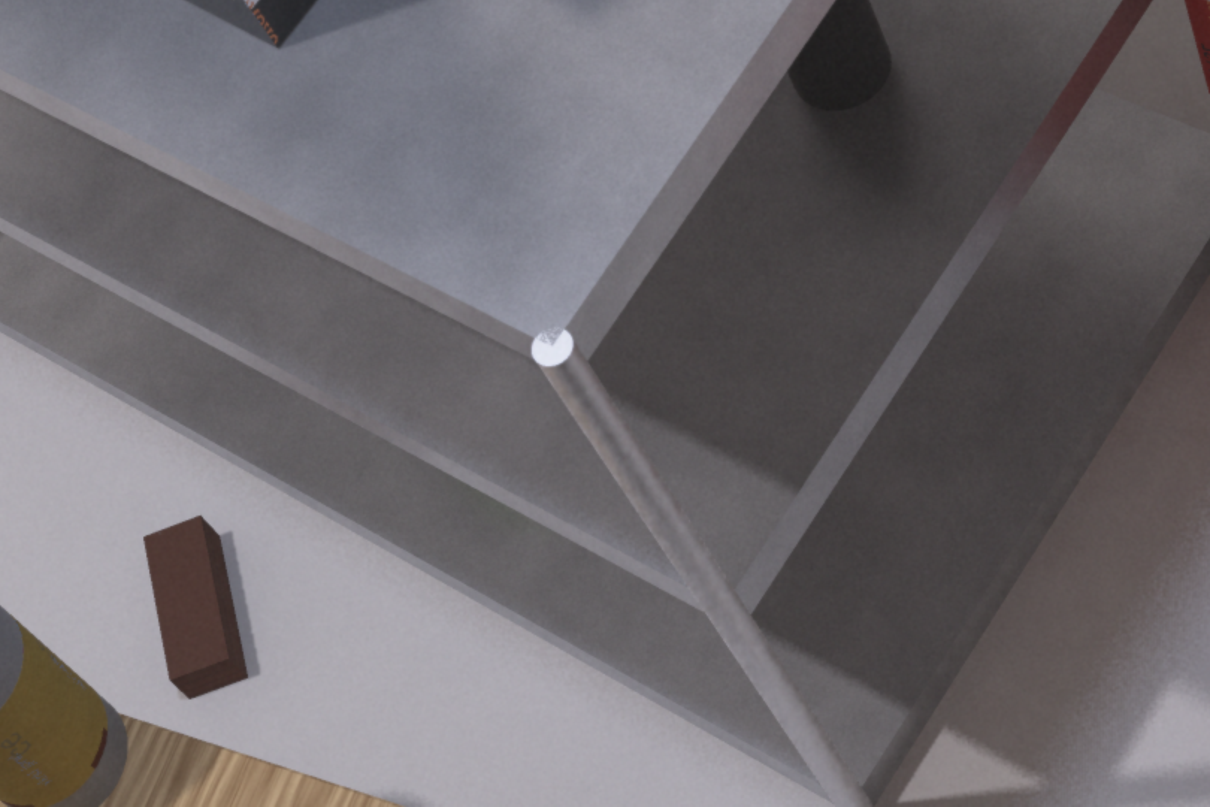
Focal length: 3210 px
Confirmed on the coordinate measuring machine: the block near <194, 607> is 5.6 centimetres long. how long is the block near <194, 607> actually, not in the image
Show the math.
Physical size ≈ 5.6 cm (as stated)
No estimate is needed, so the answer is 5.6 cm.
